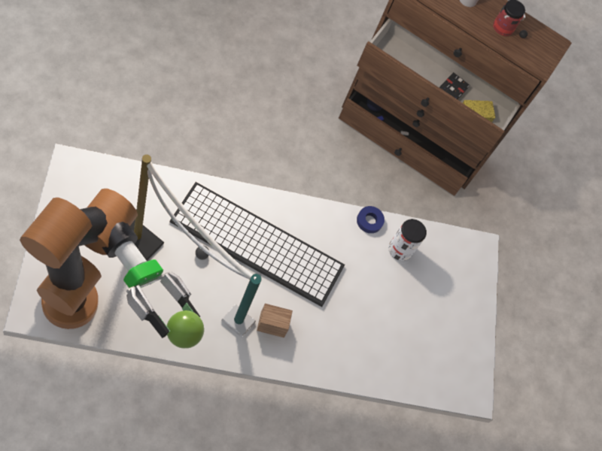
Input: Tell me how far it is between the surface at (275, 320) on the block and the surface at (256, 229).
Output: As the crow flies, the surface at (275, 320) on the block to the surface at (256, 229) is 0.9 feet.
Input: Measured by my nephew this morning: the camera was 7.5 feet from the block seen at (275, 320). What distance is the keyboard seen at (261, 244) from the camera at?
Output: The z-distance from the camera to the keyboard seen at (261, 244) is 7.9 feet.
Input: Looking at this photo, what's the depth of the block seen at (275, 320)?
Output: The distance from the camera to the block seen at (275, 320) is 7.5 feet.
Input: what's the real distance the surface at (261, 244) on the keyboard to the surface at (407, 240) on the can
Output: Measured in 3D, the distance from the surface at (261, 244) on the keyboard to the surface at (407, 240) on the can is 1.2 feet.
